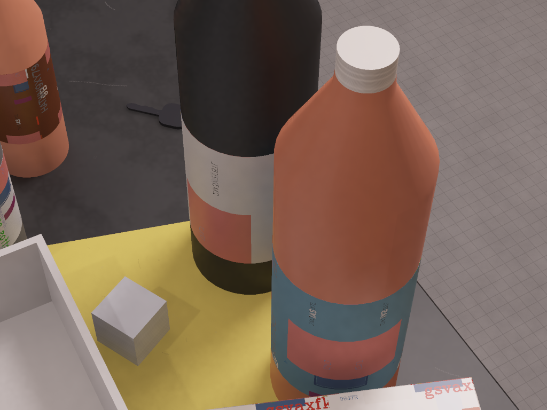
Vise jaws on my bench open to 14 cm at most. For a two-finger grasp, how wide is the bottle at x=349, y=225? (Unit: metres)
roughly 0.085 m
